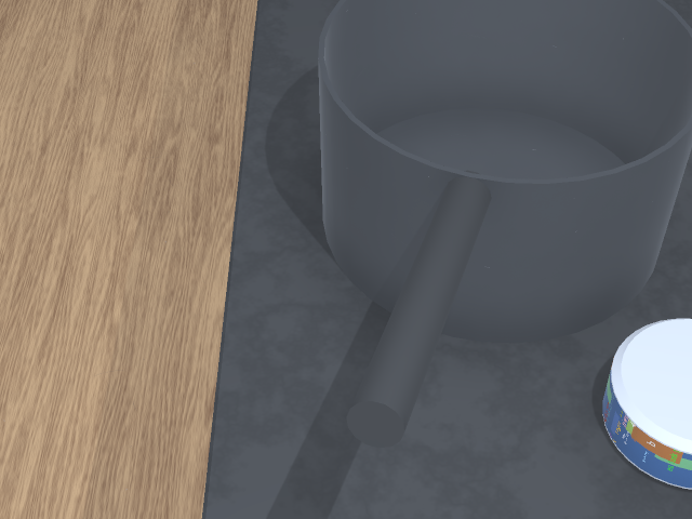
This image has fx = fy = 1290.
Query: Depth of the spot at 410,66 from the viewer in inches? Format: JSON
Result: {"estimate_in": 30.3}
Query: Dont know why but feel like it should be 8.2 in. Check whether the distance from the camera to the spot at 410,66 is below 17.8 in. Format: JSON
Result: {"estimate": false}
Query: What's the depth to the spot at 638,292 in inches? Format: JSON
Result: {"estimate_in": 27.6}
